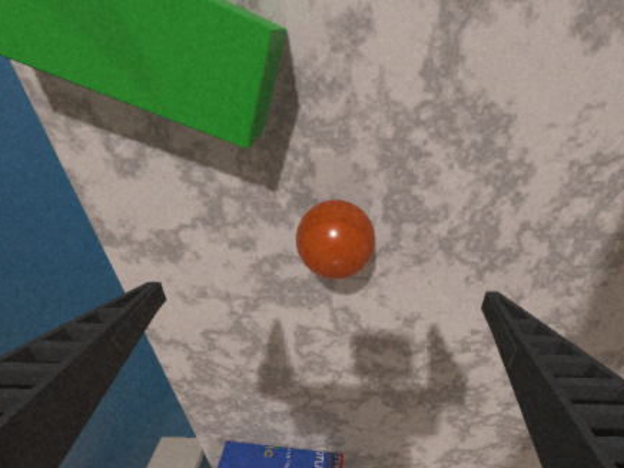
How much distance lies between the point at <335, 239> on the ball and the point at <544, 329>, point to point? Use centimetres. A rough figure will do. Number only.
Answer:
10
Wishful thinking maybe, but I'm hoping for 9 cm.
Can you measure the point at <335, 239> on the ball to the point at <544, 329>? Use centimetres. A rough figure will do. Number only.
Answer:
10
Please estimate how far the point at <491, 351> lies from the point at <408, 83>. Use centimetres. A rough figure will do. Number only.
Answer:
21
